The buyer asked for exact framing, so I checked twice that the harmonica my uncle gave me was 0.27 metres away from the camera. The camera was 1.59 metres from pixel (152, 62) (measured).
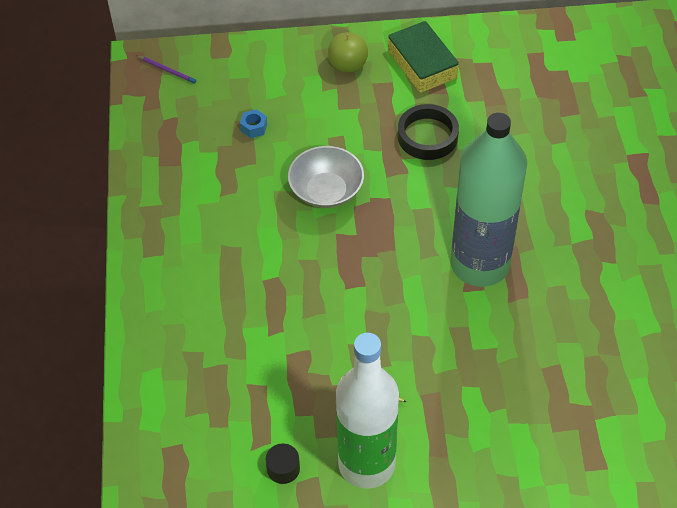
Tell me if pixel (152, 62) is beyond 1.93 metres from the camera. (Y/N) N.
